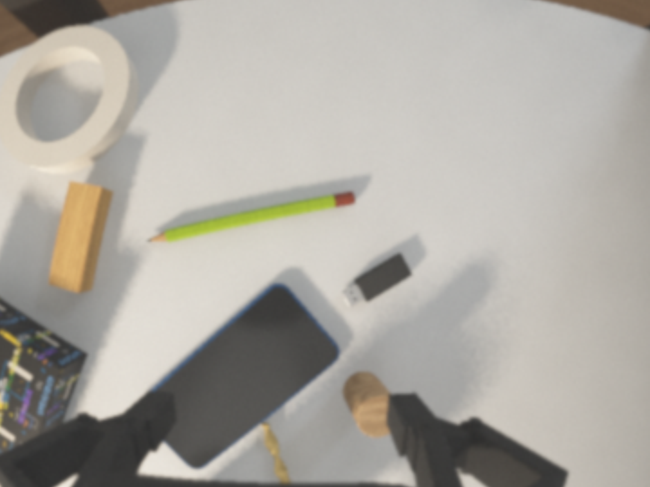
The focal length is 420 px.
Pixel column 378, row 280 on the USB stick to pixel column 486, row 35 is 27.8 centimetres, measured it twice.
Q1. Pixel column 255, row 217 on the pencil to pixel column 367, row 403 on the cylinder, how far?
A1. Approximately 16.6 centimetres.

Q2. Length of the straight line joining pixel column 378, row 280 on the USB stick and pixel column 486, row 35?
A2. 27.8 centimetres.

